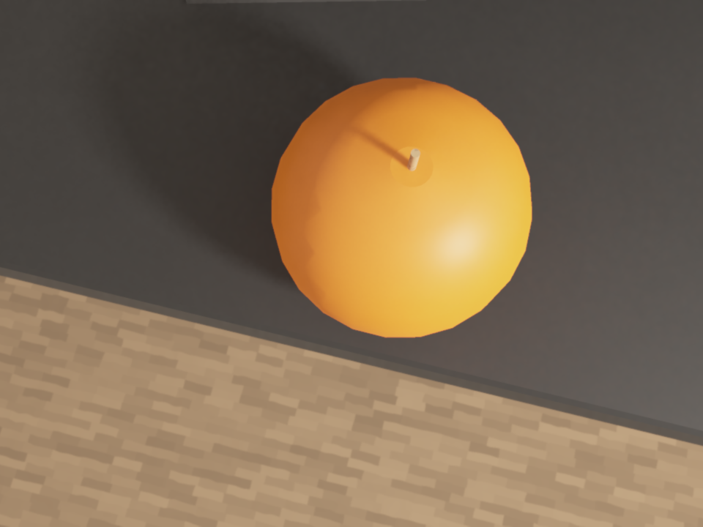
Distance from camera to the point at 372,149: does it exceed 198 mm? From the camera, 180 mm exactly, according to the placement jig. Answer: No
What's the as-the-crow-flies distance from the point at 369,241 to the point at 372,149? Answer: I get 21 mm.
